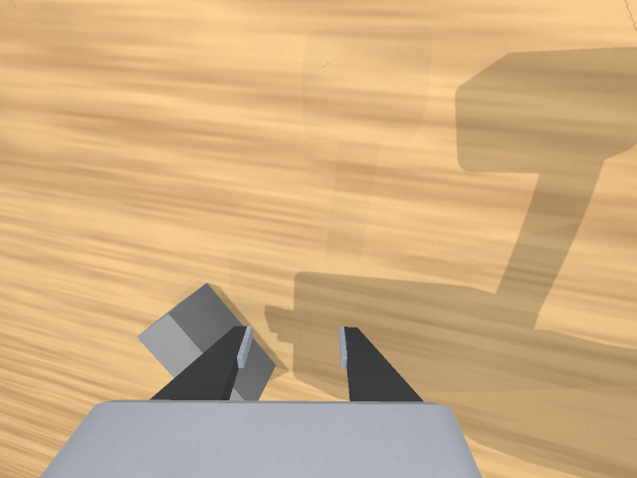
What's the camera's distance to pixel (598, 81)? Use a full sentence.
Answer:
Measured from the camera, pixel (598, 81) is 8.6 cm away.
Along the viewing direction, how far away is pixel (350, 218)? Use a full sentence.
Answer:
The distance from the camera to pixel (350, 218) is 11.6 cm.
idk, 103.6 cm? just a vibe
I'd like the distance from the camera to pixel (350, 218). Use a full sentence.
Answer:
Pixel (350, 218) is at a depth of 11.6 cm.
